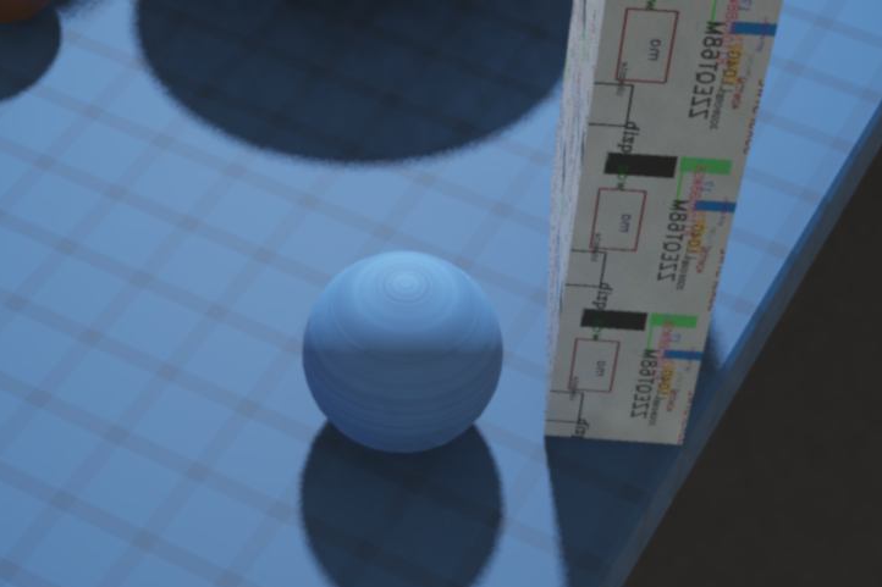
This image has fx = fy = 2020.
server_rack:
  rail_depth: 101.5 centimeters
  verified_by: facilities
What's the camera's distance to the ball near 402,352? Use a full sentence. In camera coordinates, the ball near 402,352 has a depth of 50.6 centimeters.
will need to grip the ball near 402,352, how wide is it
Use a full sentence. The ball near 402,352 has a width of 5.1 centimeters.
